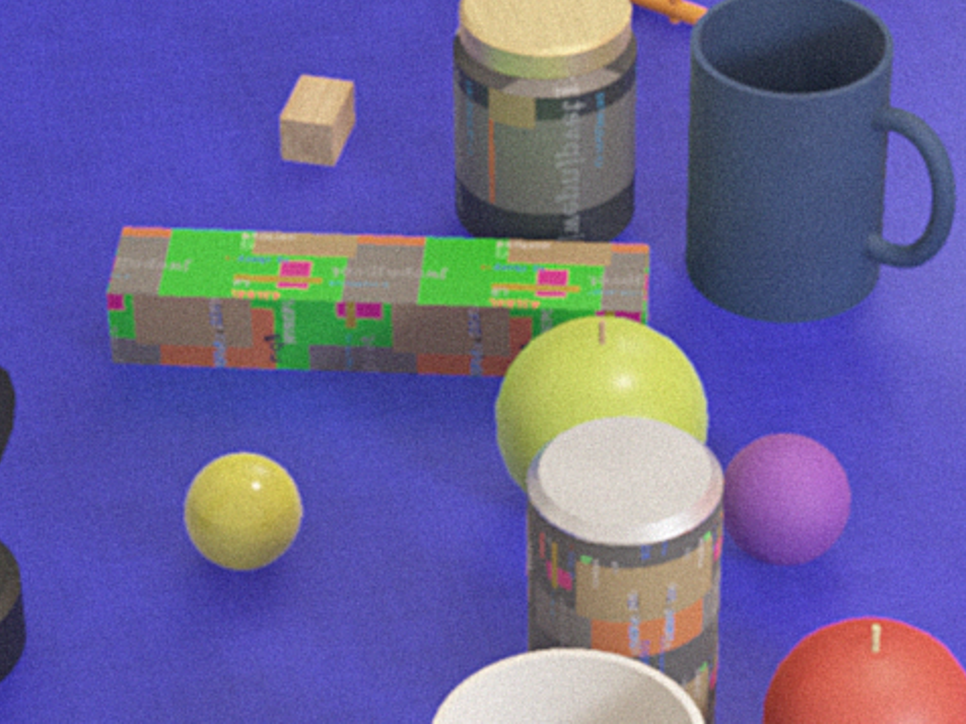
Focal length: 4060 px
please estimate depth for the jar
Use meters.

Approximately 1.61 metres.

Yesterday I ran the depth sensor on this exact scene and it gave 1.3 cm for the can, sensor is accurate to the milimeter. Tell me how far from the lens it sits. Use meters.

That 1.3 cm doesn't fit this picture. I'd estimate 1.34 metres.

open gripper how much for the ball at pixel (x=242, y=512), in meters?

Approximately 0.04 metres.

